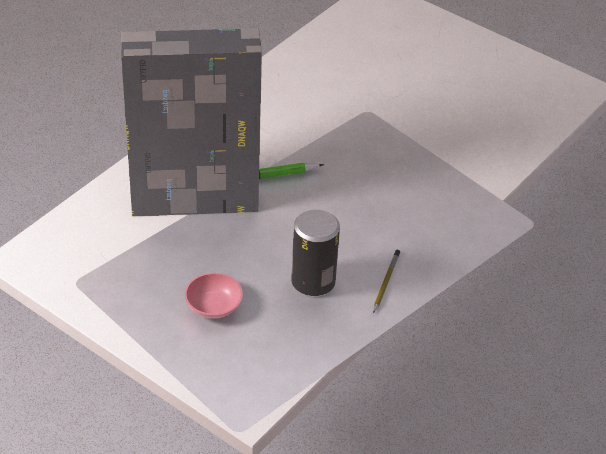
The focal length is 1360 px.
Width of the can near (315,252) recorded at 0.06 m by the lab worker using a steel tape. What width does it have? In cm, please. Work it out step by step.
True size = 6.0 cm (from the question)
There's nothing to calculate: the width is 6.0 cm.
